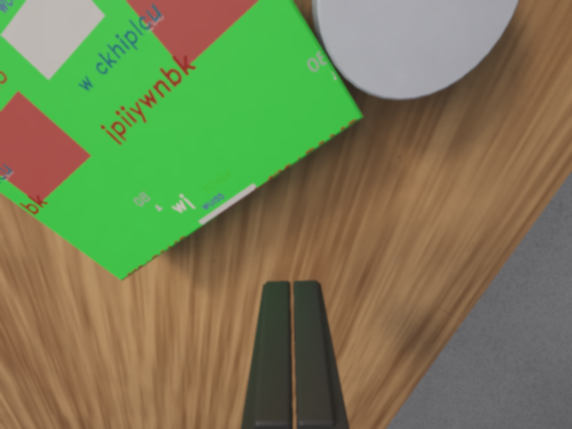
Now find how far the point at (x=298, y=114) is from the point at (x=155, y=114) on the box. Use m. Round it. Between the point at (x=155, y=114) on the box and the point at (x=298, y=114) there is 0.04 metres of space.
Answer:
0.04
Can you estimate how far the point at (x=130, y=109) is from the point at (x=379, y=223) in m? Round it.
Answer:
0.1
